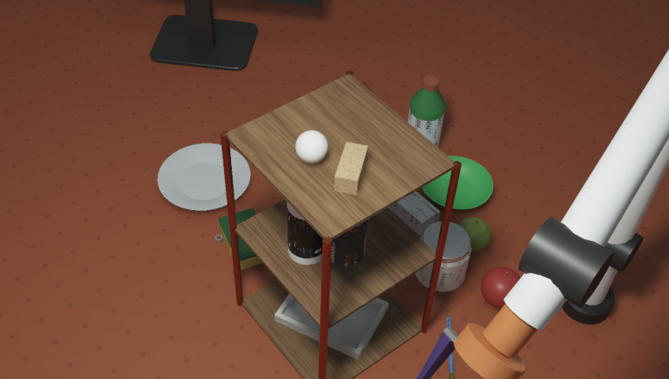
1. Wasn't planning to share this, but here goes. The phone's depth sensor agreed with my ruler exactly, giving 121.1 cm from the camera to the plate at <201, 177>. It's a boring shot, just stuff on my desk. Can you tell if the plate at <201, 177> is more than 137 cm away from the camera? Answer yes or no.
no
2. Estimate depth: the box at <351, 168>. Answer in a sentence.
The box at <351, 168> is at a depth of 78.9 cm.
